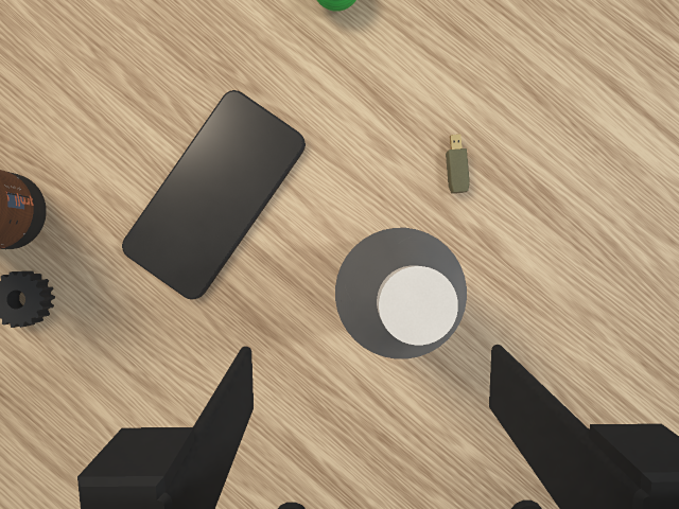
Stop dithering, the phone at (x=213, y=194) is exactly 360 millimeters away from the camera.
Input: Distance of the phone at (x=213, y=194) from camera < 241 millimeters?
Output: No.
